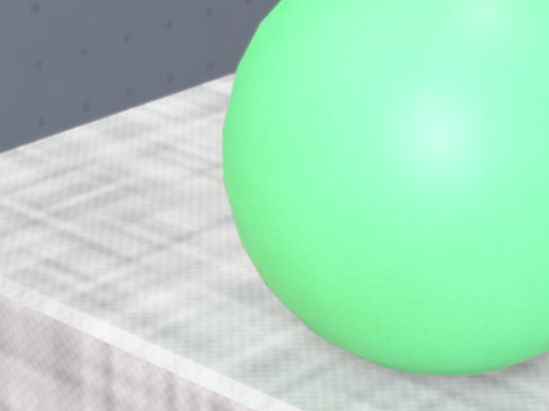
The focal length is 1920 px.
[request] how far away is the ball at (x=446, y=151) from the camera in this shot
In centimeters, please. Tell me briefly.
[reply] Roughly 25.3 cm from the viewpoint.
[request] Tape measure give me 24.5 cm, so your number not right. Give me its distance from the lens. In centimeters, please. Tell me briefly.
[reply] 24.5 cm, going by the figure you gave.
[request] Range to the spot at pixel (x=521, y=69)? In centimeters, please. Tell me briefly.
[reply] 24.7 cm.
